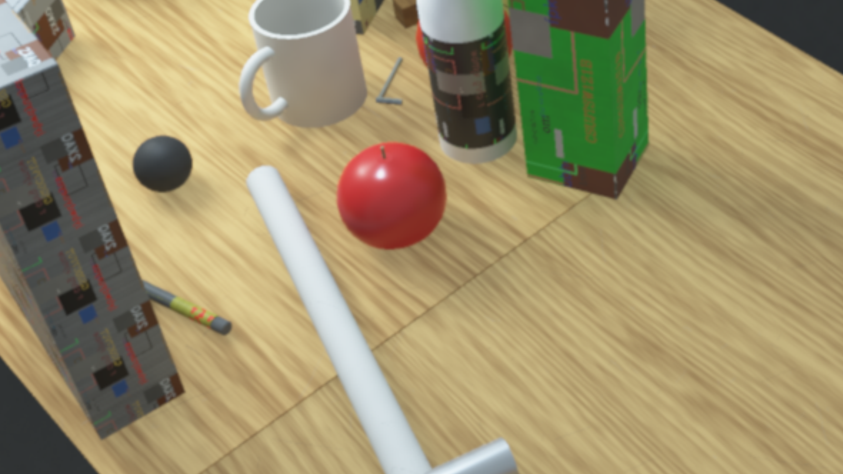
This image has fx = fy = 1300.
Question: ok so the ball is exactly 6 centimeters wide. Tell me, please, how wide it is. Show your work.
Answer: Physical span = 6.0 cm (from the question)
There's nothing to calculate: the width is 6.0 cm.
